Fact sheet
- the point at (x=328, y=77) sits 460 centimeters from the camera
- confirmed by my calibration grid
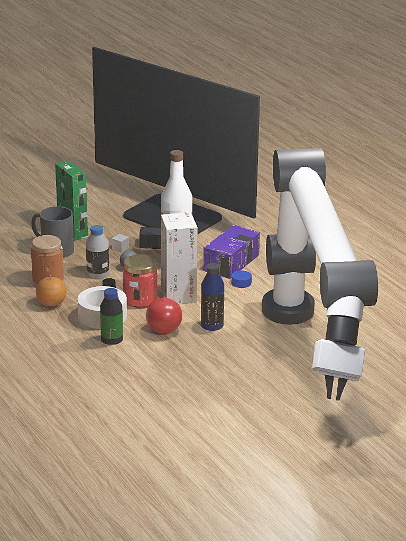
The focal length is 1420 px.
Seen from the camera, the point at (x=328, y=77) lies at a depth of 460 centimeters.
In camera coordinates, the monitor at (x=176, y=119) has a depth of 357 centimeters.
